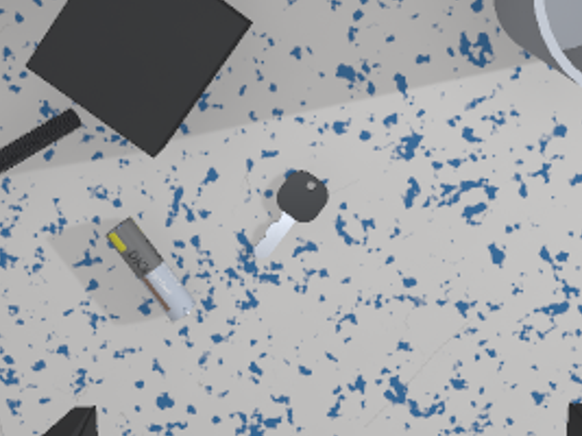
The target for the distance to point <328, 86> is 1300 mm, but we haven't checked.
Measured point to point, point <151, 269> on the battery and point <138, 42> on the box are 101 mm apart.
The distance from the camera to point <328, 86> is 362 mm.
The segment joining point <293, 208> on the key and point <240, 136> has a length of 40 mm.
